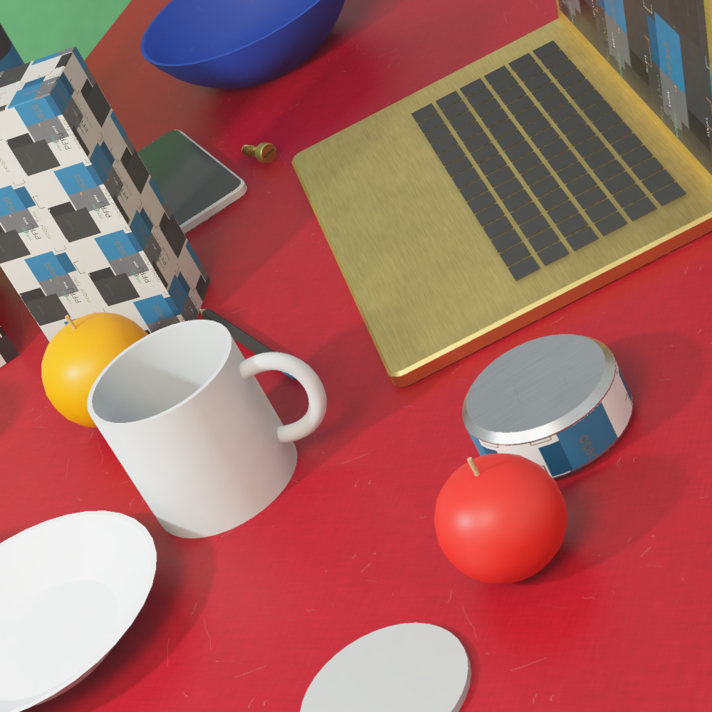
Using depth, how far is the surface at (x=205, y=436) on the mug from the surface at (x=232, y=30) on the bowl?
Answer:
0.646 meters
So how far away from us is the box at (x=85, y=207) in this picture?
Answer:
1.23 meters
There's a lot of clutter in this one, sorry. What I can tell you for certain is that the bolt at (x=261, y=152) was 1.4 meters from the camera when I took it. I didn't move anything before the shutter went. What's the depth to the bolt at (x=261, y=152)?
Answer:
1.4 meters
